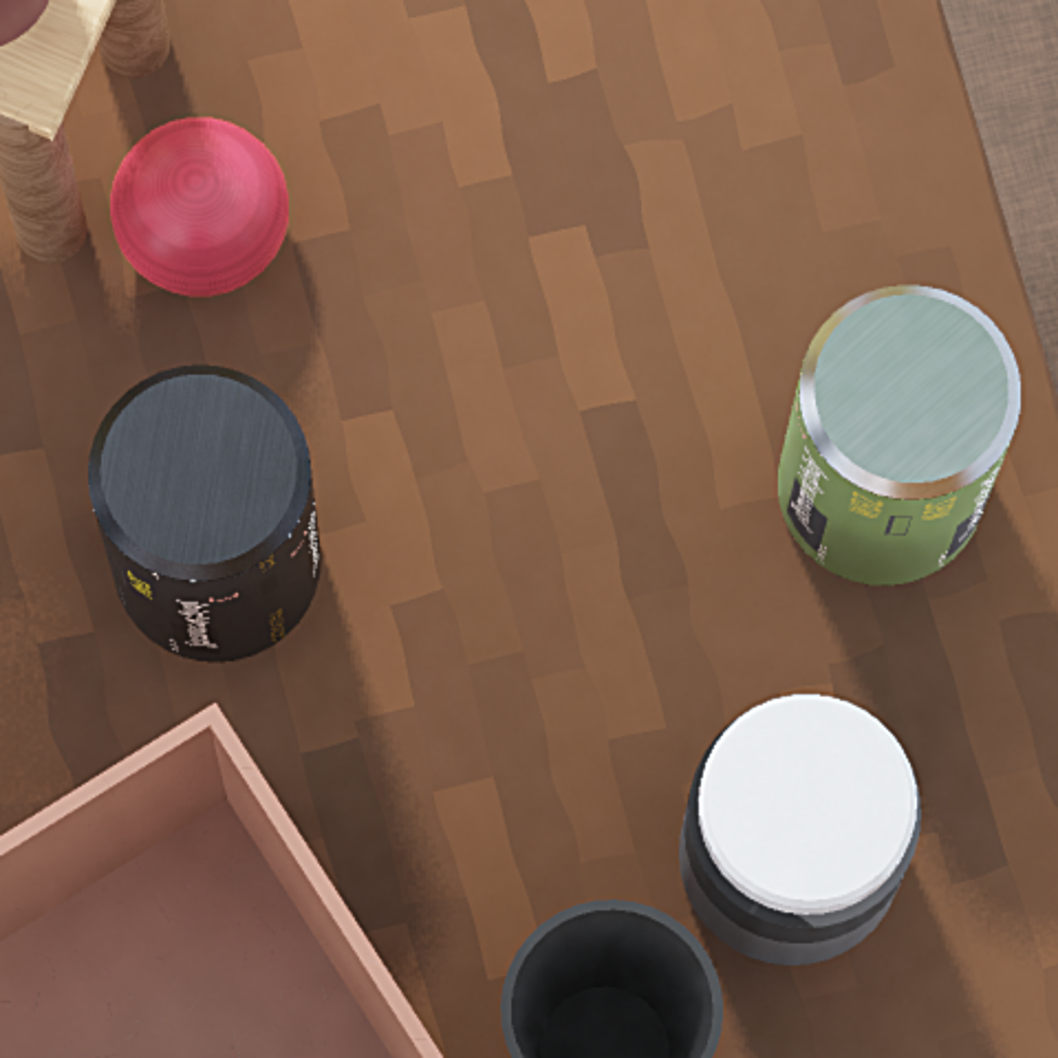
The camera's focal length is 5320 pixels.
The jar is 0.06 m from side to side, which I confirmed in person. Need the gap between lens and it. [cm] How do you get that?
Real span = 6.0 cm (given)
Endpoints: (694, 778), (899, 880)
Span in the image = sqrt((899 - 694)**2 + (880 - 778)**2) = 229 px
Distance from the camera = focal length * real span / span in the image = 5320 * 6.0 / 229 = 139.4 cm
